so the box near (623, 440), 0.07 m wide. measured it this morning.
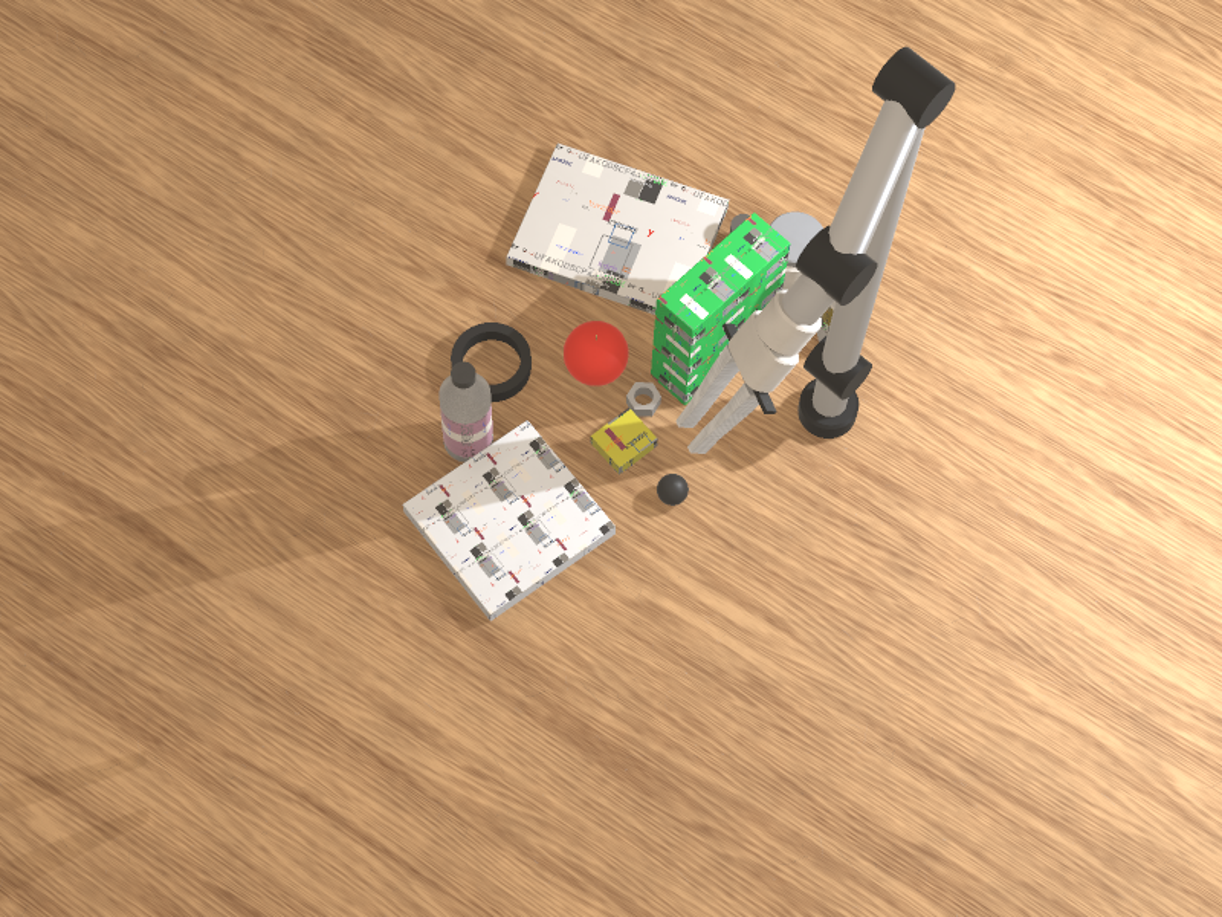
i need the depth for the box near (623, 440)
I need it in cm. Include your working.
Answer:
Actual size = 7.0 cm (from the question)
Opposite edges: (603, 456), (644, 425)
Apparent size = sqrt((644 - 603)**2 + (456 - 425)**2) = 51 px
Focal length ~ 2450 px
Distance = focal length * actual size / apparent size = 2450 * 7.0 / 51 = 336.3 cm
